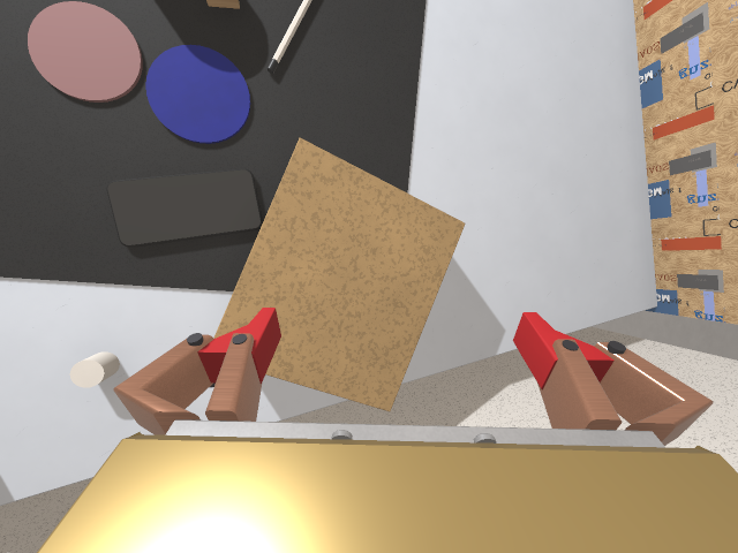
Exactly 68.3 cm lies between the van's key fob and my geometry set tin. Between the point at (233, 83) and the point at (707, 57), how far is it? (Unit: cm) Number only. 61.7
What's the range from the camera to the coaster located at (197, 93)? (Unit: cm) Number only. 30.9
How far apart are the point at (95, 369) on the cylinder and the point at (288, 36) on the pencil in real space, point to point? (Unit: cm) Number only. 41.1
